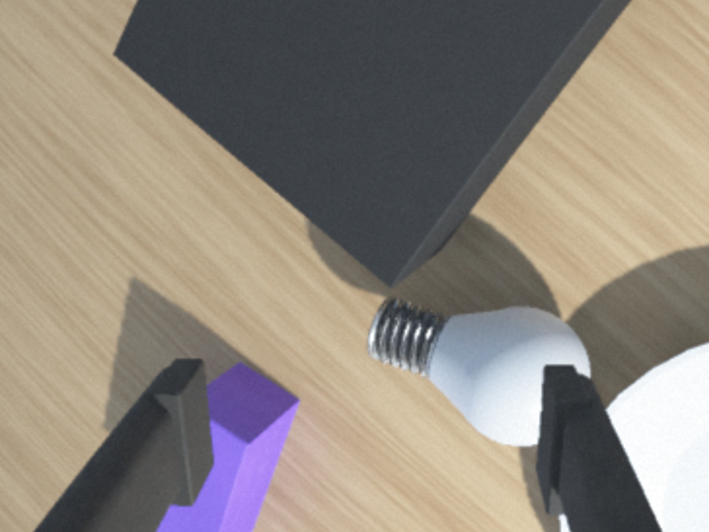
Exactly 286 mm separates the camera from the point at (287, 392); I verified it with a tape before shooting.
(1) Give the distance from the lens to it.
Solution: 286 mm
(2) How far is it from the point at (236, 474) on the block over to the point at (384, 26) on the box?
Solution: Approx. 154 mm
